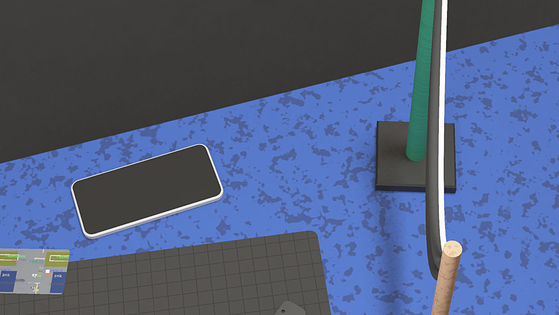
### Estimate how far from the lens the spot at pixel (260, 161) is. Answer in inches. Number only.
50.4

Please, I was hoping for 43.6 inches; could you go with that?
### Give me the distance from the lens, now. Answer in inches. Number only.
50.4

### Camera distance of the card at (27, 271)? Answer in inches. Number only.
47.6

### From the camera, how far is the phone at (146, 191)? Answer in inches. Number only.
49.4

